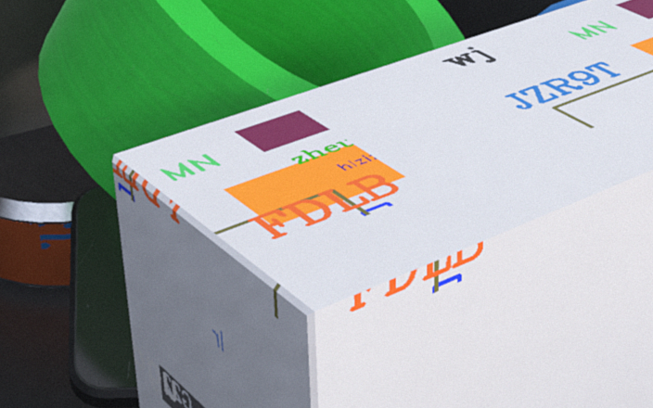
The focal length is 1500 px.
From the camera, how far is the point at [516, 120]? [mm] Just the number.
259
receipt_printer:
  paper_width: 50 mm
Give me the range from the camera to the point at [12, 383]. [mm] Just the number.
453
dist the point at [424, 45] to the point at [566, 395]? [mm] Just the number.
162
